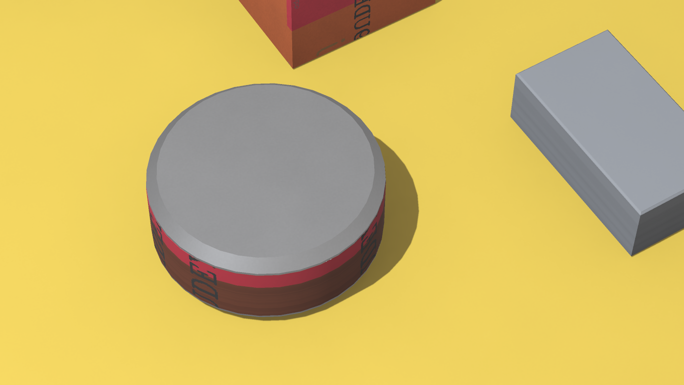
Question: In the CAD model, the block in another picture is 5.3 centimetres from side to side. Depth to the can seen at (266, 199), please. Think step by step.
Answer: Real span: about 8.3 cm
Edges: (147, 200), (384, 200)
Span in the image = 384 - 147 = 237 px
Focal length: about 1860 px
Depth = focal length * real span / span in the image = 1860 * 8.3 / 237 = 65.1 cm
